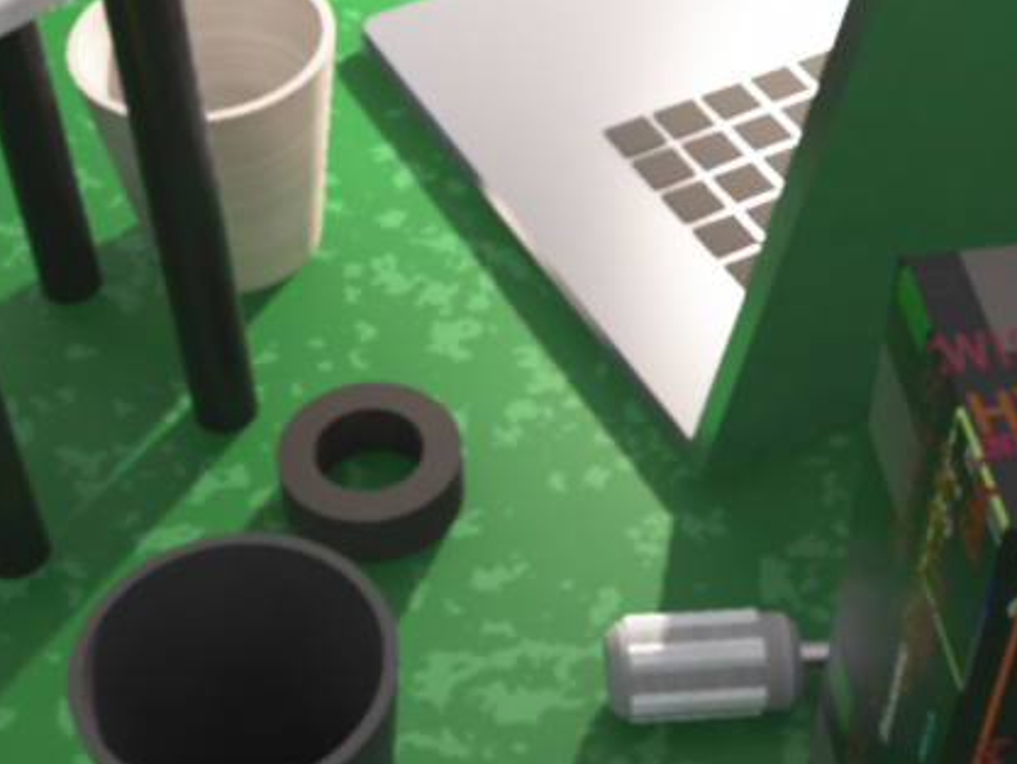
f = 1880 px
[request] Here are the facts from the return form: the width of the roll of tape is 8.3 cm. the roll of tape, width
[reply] The true width of the roll of tape is 8.3 cm.
